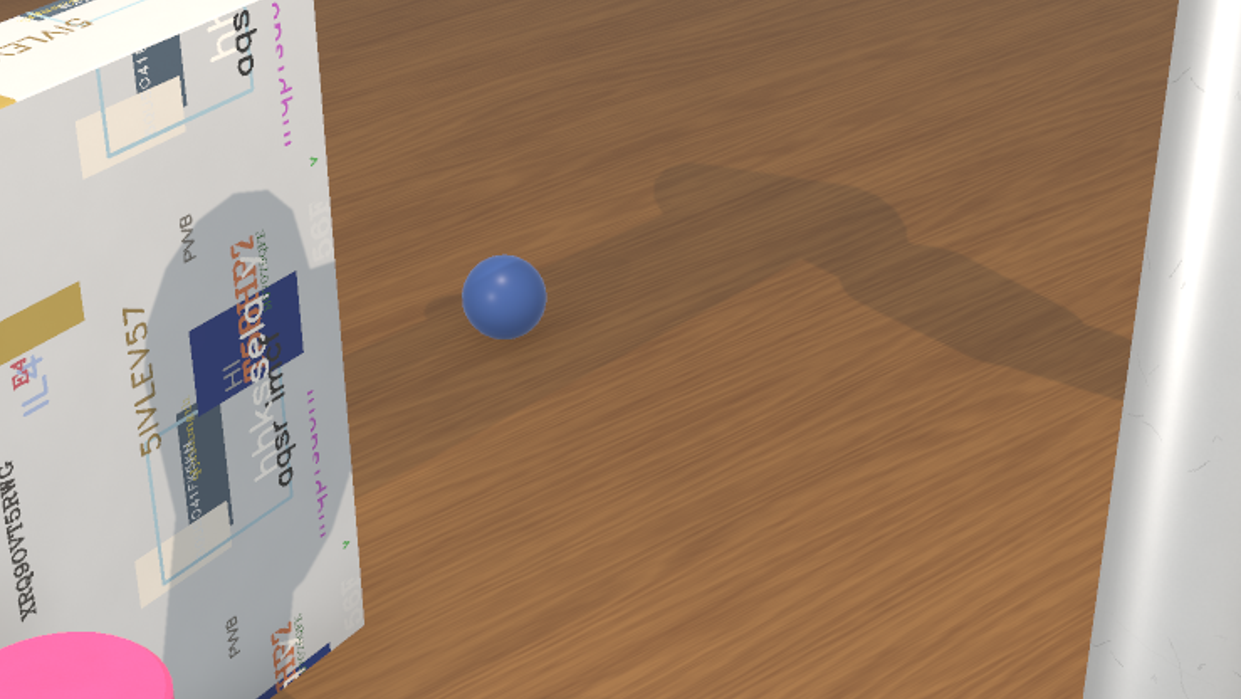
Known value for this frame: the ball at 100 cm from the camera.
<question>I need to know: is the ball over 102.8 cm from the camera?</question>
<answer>no</answer>
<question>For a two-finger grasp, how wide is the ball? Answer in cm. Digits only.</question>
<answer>4</answer>
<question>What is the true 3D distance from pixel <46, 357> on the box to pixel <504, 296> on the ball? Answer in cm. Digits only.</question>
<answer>38.2</answer>
